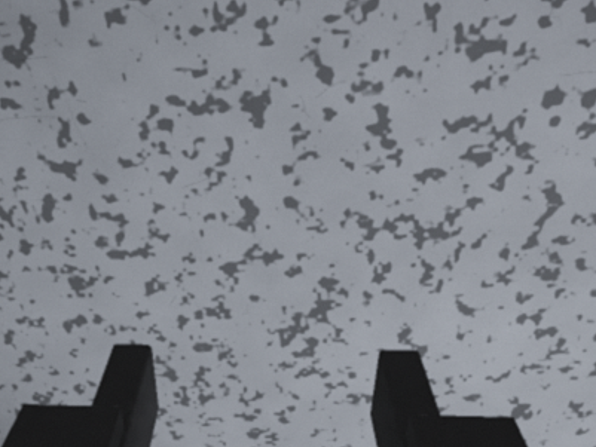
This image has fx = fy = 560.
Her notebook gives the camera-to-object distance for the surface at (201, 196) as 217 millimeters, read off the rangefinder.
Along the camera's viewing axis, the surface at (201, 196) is 217 millimeters out.
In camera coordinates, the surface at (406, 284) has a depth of 241 millimeters.
